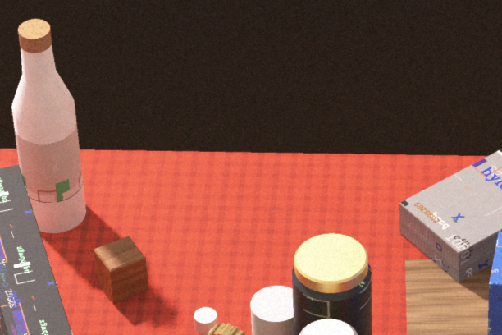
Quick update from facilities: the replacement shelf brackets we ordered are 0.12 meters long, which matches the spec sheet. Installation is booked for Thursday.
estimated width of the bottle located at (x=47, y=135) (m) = 0.06
